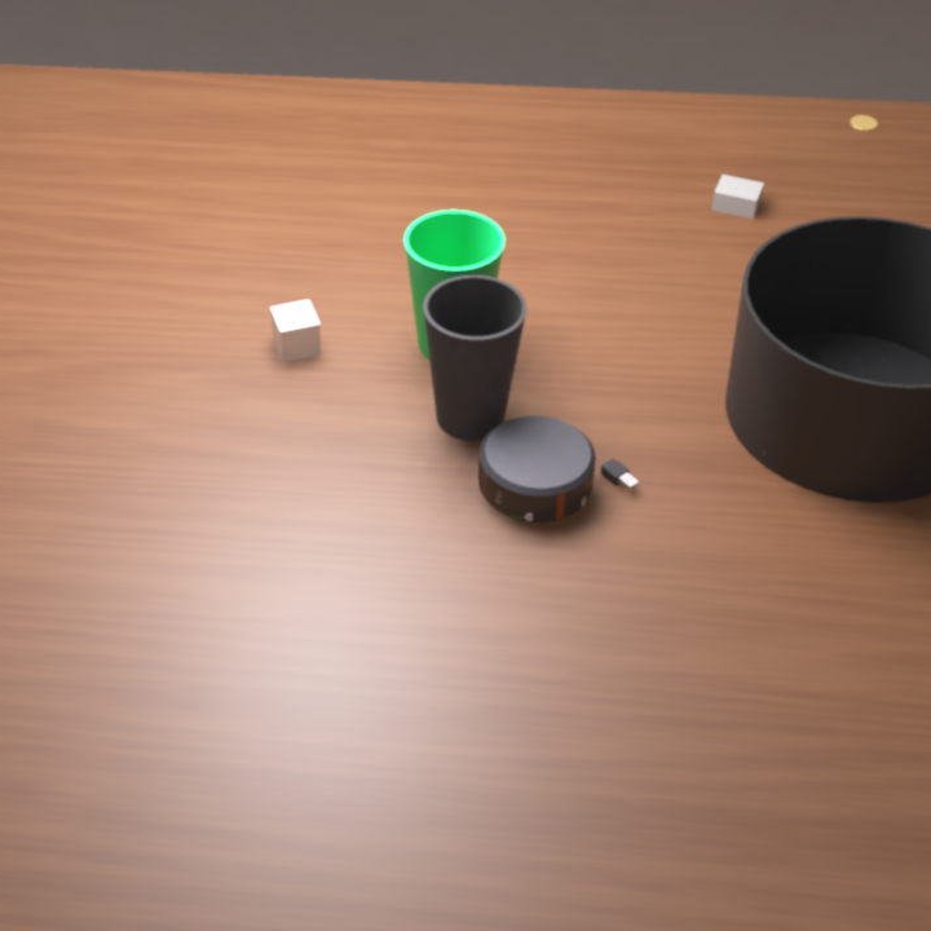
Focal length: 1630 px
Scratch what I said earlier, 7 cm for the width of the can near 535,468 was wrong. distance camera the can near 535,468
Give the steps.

Actual span ≈ 8.3 cm
Endpoints: (479, 468), (594, 468)
Apparent span = 594 − 479 = 115 px
Depth = focal length × actual span ÷ apparent span = 1630 × 8.3 ÷ 115 = 117.6 cm
